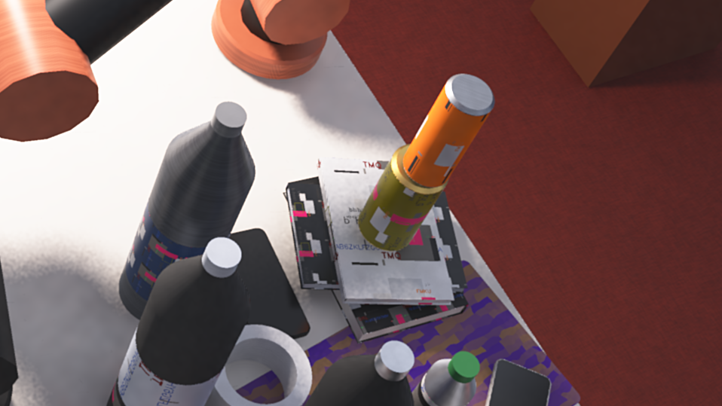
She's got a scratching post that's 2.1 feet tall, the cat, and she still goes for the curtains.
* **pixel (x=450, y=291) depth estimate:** 5 feet
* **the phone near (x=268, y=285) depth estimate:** 5 feet
